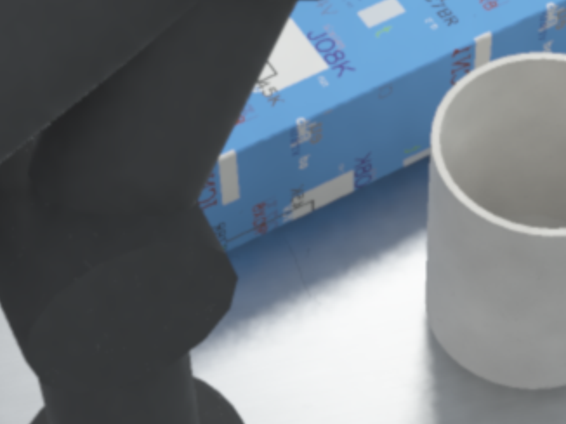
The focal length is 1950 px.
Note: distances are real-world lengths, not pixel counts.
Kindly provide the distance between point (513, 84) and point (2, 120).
29.1 centimeters.
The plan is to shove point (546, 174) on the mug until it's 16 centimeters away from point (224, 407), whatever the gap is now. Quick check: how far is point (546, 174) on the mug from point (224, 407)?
17.4 centimeters.
